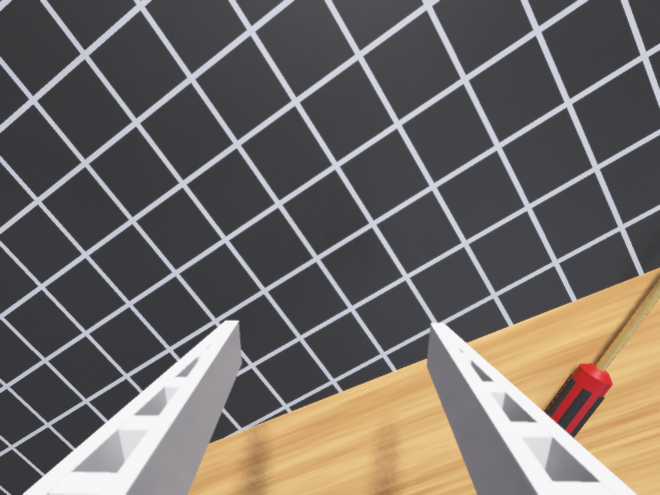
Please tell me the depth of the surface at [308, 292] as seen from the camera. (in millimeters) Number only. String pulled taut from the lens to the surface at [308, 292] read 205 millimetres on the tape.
205
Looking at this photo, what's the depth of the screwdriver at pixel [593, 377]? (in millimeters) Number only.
198
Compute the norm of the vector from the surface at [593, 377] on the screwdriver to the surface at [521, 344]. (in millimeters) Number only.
41
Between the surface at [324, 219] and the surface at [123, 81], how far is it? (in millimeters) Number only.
128
